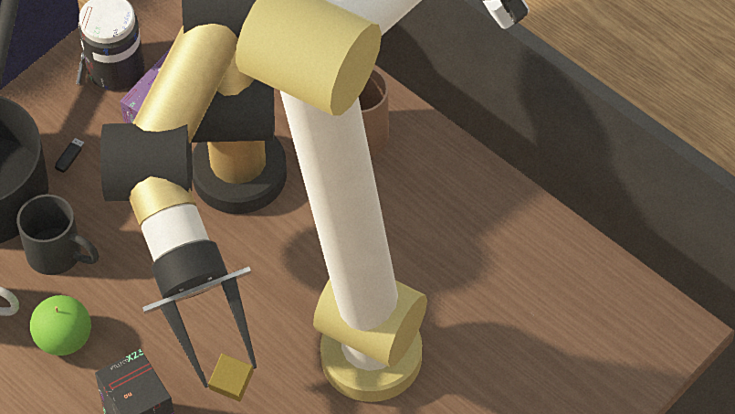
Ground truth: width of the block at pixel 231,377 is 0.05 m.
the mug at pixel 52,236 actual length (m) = 0.12
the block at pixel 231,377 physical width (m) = 0.05
